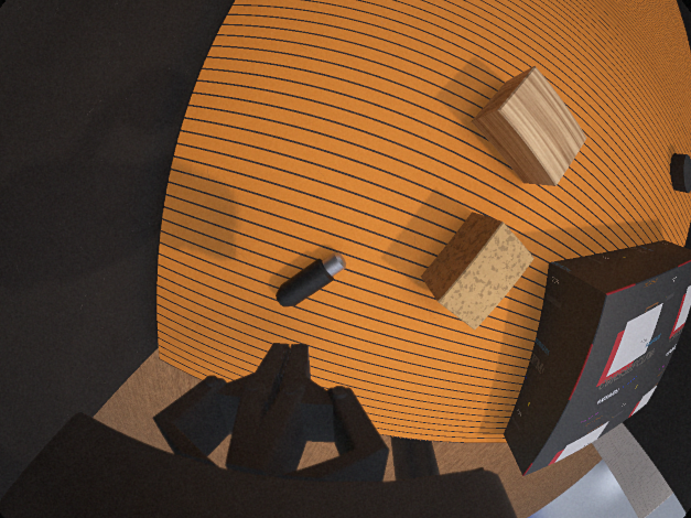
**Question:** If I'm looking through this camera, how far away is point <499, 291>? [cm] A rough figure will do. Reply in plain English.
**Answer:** Point <499, 291> has a depth from the camera of 14 cm.

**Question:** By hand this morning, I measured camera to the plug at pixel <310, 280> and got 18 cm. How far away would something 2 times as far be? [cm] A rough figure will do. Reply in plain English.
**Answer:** That comes to 36 cm.

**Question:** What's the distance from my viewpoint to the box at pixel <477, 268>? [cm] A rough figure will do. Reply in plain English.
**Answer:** Along the camera's viewing axis, the box at pixel <477, 268> is 15 cm out.

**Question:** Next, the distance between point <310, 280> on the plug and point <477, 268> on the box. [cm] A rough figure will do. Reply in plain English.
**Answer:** In the real scene, point <310, 280> on the plug and point <477, 268> on the box are separated by 11 cm, point to point.

